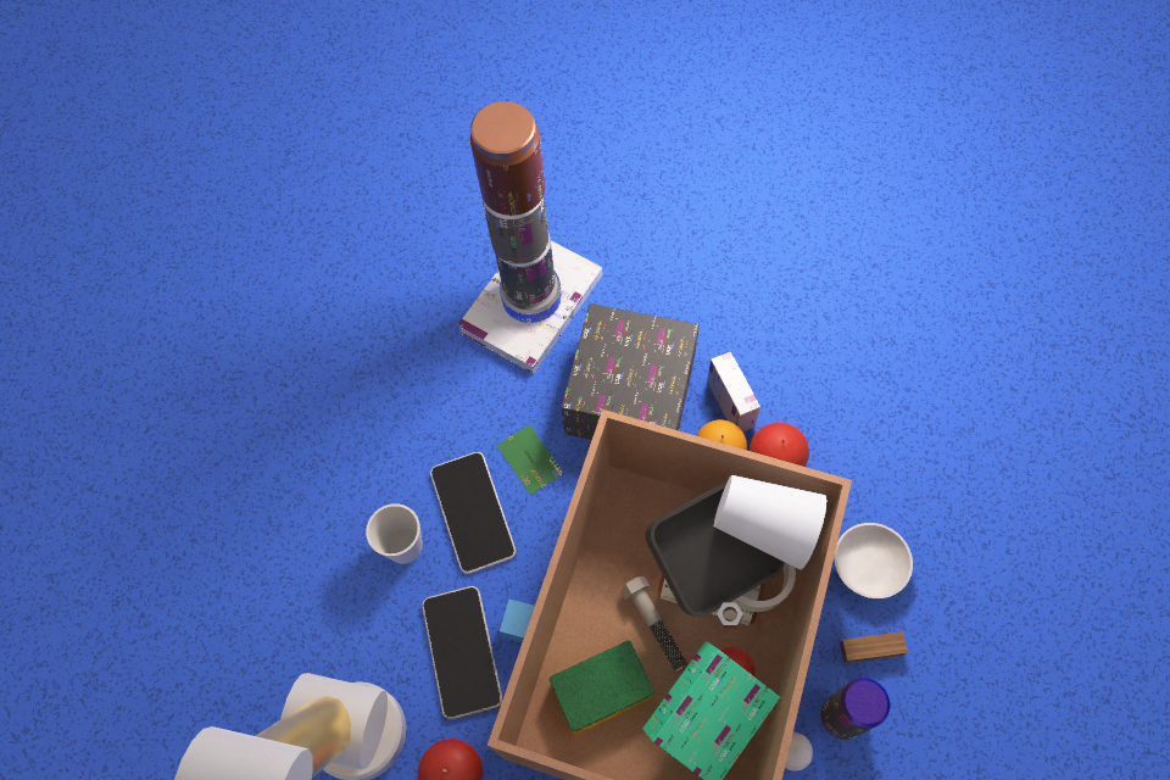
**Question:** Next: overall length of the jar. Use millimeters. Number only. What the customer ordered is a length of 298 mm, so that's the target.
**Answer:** 131

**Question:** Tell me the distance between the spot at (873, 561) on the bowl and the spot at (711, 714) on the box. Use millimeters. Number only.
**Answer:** 318

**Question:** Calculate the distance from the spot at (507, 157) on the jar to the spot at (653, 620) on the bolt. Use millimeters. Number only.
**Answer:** 580

